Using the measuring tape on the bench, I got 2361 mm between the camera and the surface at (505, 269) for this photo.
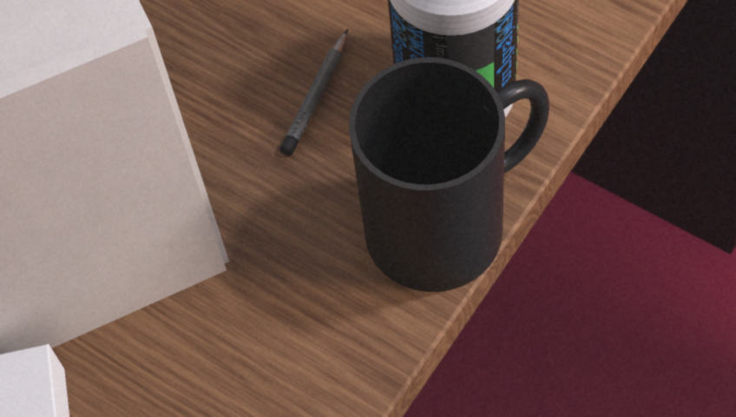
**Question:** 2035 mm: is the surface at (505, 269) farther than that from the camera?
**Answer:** yes

